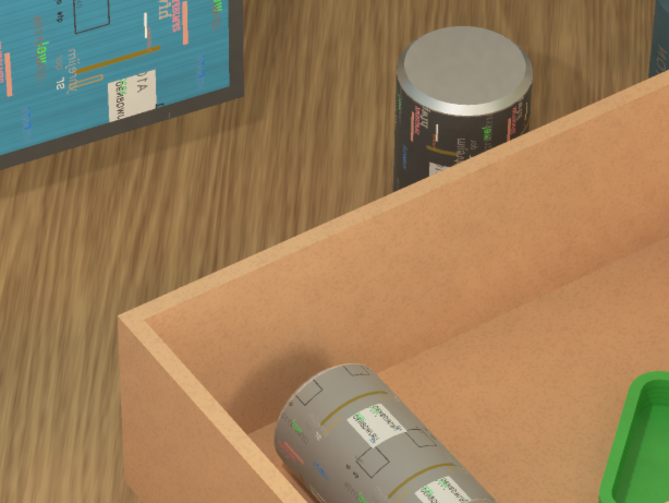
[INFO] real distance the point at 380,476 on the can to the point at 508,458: 0.12 m
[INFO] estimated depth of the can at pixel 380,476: 1.8 m
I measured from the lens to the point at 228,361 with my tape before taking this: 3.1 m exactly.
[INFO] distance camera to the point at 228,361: 3.1 m
